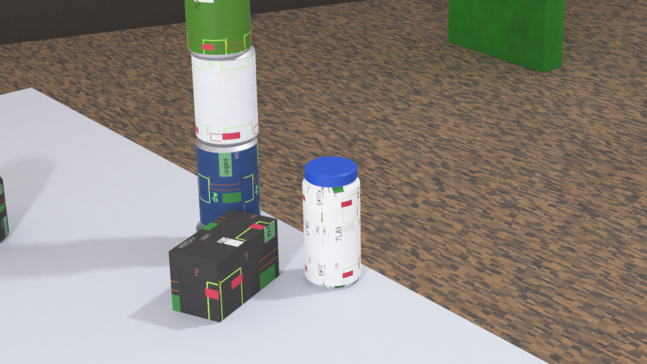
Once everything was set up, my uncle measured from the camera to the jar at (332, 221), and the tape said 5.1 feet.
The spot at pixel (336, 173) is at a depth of 5.1 feet.
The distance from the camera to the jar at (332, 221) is 5.1 feet.
